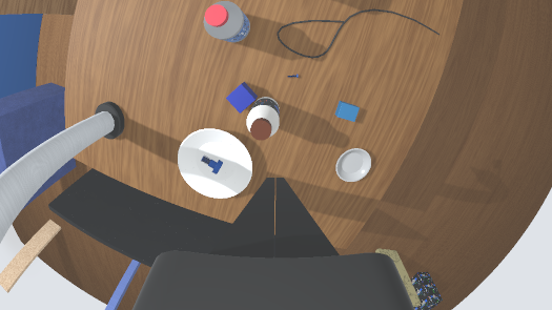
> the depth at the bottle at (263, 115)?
around 32.6 cm
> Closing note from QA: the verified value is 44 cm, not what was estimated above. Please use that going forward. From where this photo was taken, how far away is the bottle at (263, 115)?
44 cm
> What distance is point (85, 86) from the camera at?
around 53.9 cm
